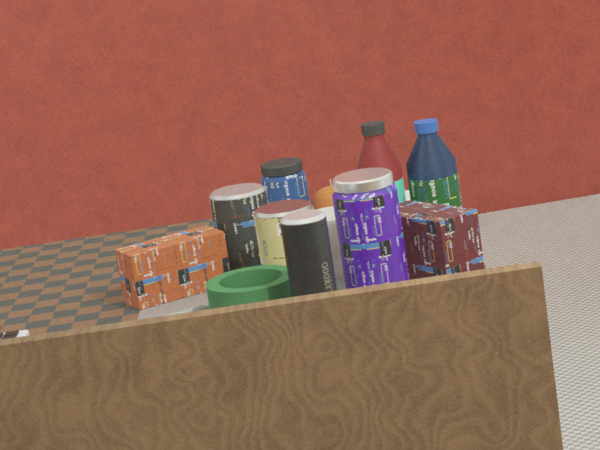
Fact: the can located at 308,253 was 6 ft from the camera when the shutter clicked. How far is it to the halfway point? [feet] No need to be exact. 3
